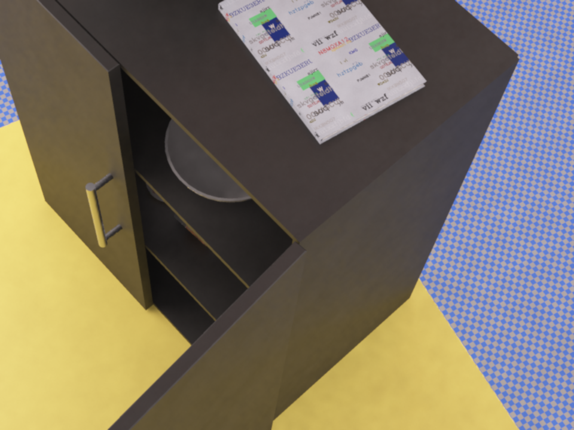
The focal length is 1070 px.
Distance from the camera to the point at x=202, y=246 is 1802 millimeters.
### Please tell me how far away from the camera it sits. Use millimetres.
The z-distance from the camera to the point at x=202, y=246 is 1802 millimeters.

